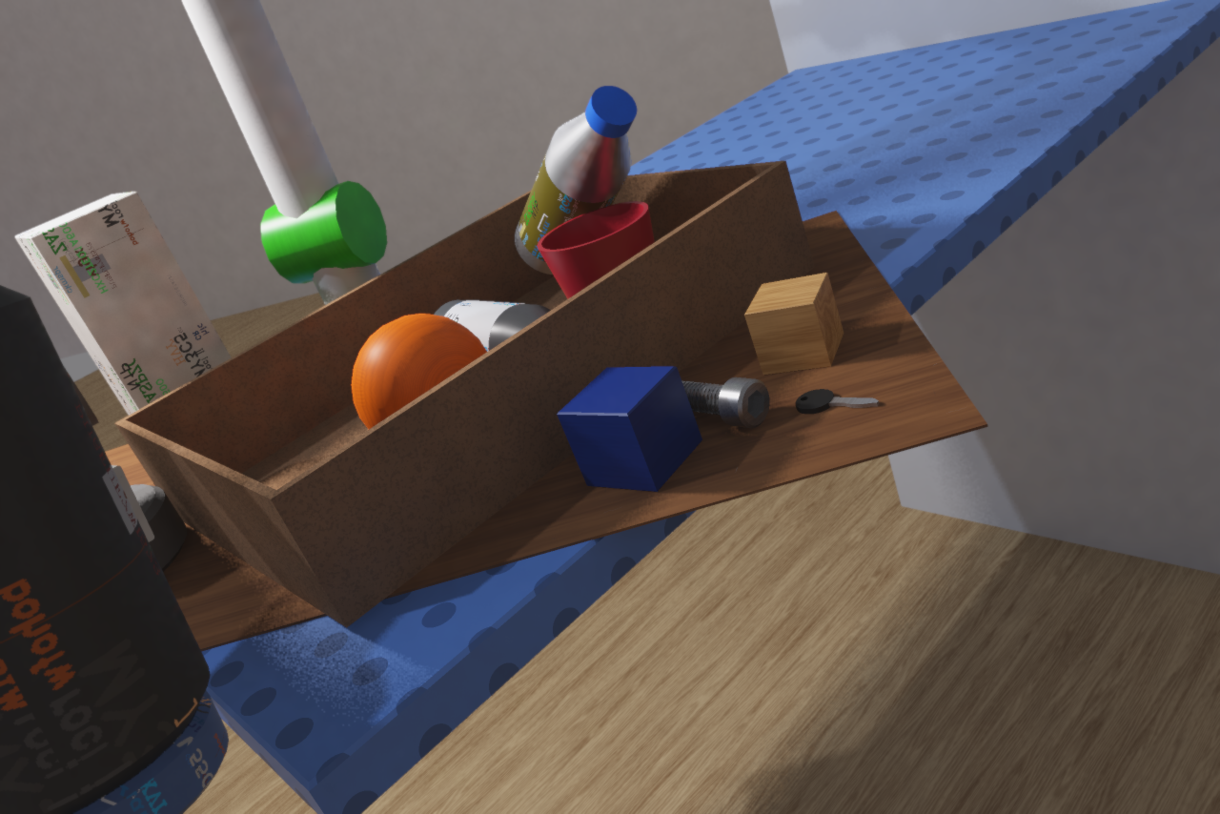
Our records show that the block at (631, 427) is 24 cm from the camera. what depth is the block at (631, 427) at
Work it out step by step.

Depth = 24.0 cm, as given
Answer: 24.0 cm
